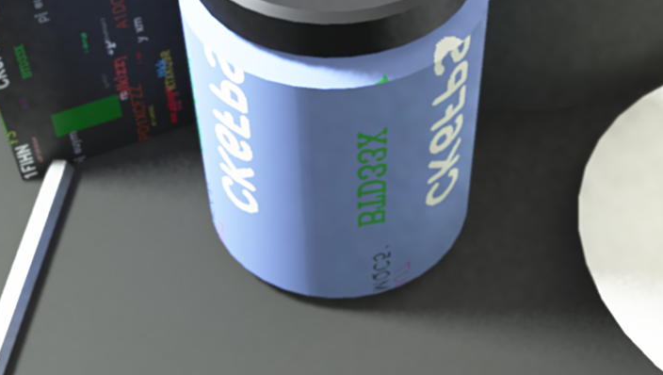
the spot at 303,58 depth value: 11.7 inches
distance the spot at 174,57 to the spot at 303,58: 4.2 inches
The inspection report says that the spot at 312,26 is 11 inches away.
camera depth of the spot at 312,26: 11 inches
